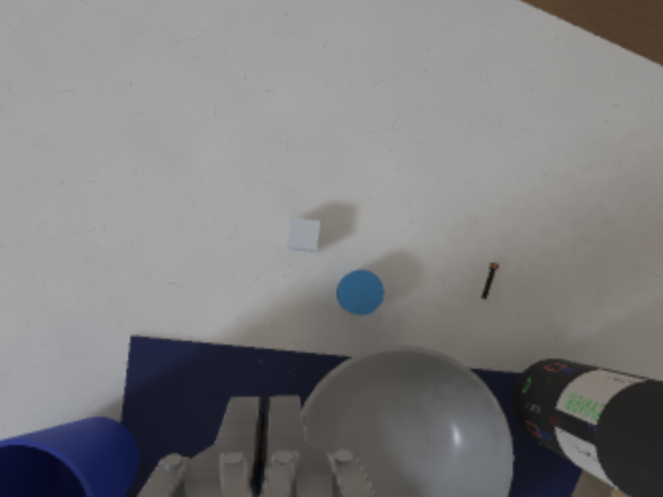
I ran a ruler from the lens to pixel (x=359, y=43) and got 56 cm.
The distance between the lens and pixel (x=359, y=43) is 56 cm.
